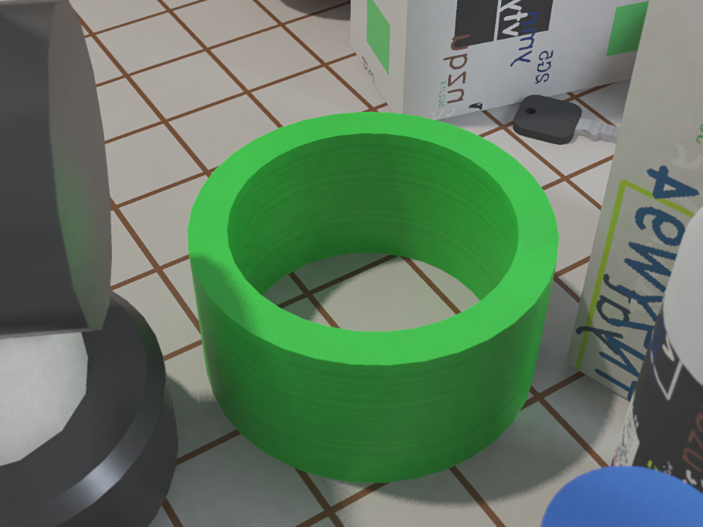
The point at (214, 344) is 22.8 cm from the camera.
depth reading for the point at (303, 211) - 26.8 cm
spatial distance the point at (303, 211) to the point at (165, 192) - 5.5 cm
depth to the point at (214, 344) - 22.8 cm
